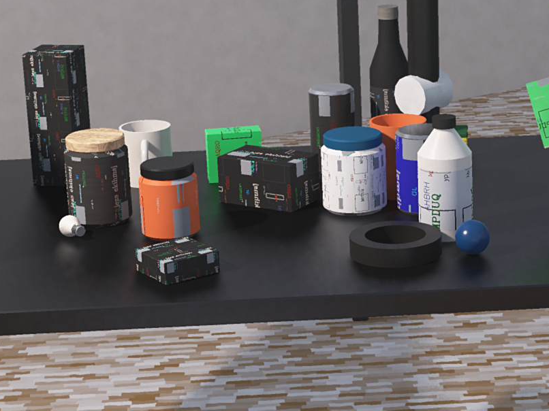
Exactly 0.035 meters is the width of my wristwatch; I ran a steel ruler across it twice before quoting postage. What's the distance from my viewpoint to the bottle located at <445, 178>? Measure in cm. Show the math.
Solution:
Physical span ≈ 6.7 cm
Opposite edges: (418, 178), (471, 177)
Span in pixels = √((471 − 418)² + (178 − 177)²) = 53 px
Focal length ≈ 1690 px
Depth = focal length × physical span ÷ span in pixels = 1690 × 6.7 ÷ 53 = 213.6 cm
